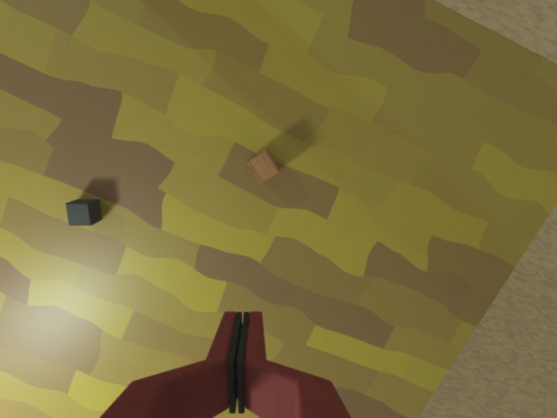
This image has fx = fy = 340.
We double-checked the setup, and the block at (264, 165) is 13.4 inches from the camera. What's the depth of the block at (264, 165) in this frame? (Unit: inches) 13.4 inches.
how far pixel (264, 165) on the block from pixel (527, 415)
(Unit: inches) Around 72.5 inches.
